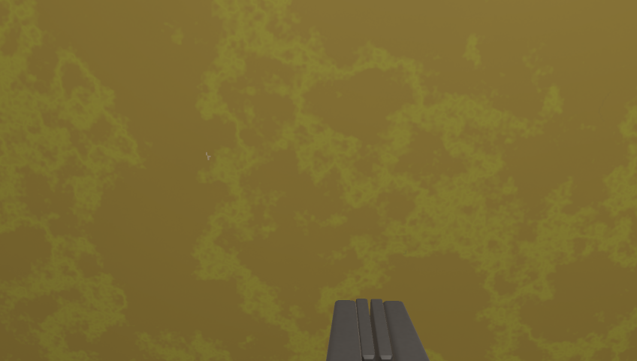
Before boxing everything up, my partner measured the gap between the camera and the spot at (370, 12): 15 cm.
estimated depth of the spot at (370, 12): 15 cm
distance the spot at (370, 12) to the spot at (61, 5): 10 cm
